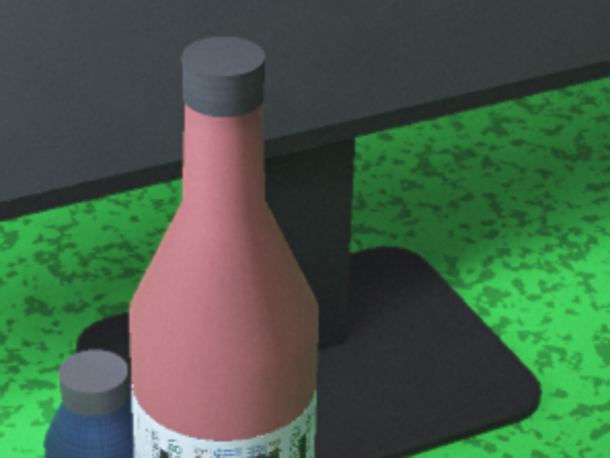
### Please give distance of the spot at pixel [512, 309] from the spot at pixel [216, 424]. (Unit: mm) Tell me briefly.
~372 millimeters

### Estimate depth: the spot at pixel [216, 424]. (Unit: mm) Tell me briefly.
The camera is 693 millimeters from the spot at pixel [216, 424].

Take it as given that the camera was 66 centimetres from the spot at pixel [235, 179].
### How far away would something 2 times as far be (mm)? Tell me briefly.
That comes to 1320 millimeters.

